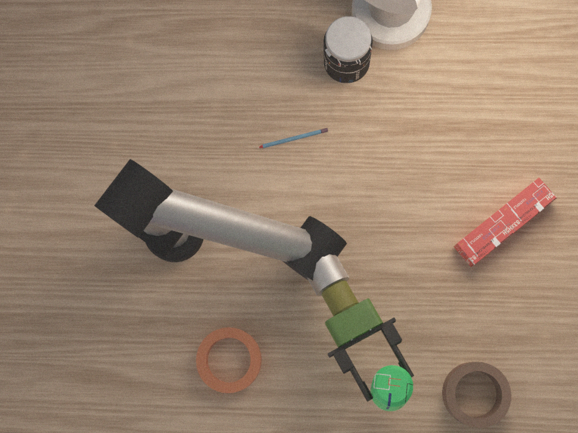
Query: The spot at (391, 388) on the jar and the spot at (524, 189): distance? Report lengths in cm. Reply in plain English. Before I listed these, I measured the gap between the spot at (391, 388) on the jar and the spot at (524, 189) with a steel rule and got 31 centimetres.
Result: Measured point to point, the spot at (391, 388) on the jar and the spot at (524, 189) are 31 centimetres apart.
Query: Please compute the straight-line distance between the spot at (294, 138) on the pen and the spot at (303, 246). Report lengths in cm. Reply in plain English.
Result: The direct distance between the spot at (294, 138) on the pen and the spot at (303, 246) works out to 18 centimetres.
